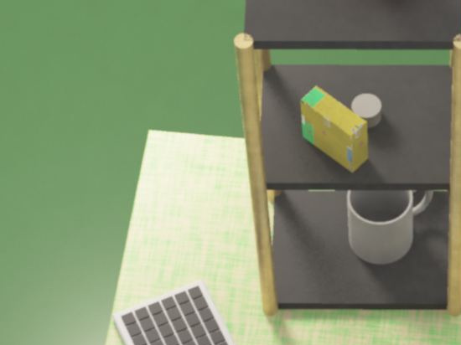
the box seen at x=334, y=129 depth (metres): 2.9
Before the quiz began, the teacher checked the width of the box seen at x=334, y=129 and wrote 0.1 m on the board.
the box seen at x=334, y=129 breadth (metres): 0.1
